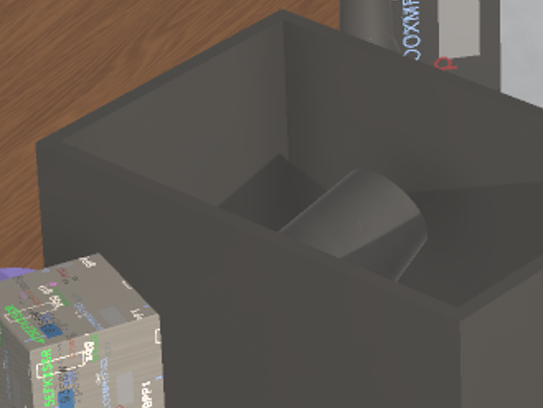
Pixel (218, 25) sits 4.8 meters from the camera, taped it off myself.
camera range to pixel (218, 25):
4.8 meters
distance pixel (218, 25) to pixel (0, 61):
0.24 meters
